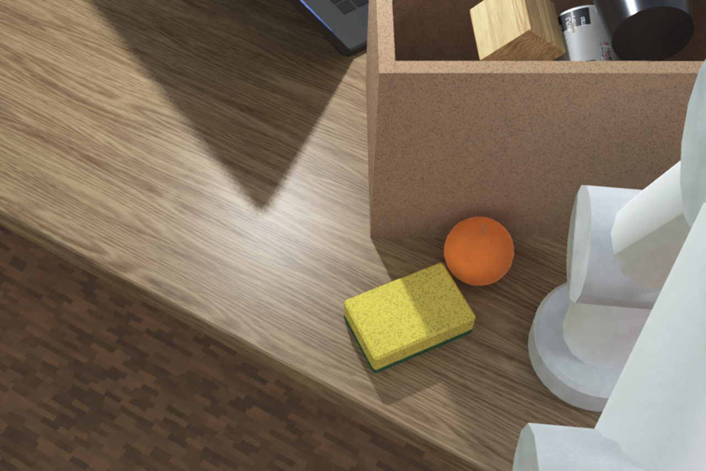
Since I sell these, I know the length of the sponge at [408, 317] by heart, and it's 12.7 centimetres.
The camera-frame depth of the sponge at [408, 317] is 104.7 centimetres.
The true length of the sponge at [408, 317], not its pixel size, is 12.7 centimetres.
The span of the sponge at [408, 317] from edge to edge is 8.5 centimetres.
